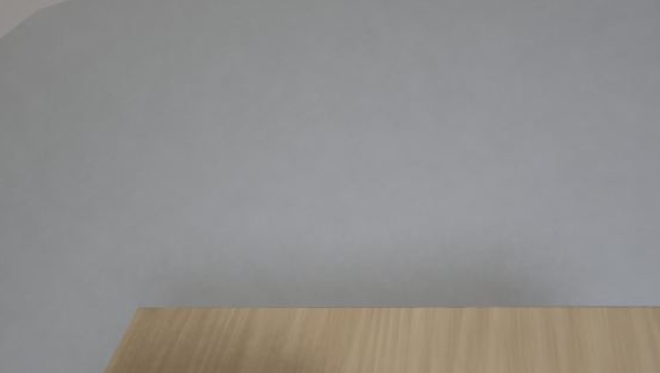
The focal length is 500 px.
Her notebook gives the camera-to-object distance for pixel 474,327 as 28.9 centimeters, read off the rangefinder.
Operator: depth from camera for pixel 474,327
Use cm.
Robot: 28.9 centimeters.
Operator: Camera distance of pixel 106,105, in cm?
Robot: 298.5 centimeters.
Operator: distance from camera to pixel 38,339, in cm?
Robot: 164.7 centimeters.
